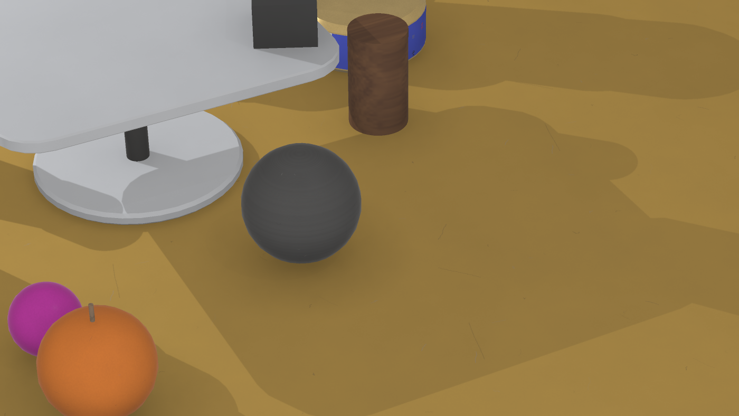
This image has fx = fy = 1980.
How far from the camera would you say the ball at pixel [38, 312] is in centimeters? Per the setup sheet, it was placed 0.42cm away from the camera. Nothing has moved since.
0.42cm can't be right. It looks like about 102.2cm.
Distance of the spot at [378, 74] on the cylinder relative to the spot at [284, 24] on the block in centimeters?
approx 9.9cm
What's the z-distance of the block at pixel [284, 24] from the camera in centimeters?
I'd estimate 111.3cm.
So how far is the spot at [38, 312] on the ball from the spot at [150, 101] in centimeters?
Estimated: 13.5cm.
